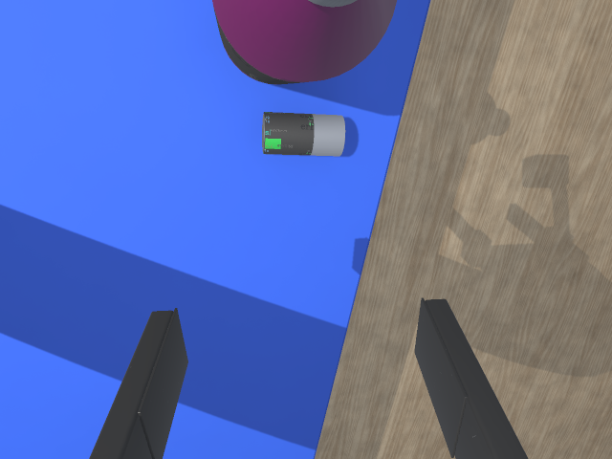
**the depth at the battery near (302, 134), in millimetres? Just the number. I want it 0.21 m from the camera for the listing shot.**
264

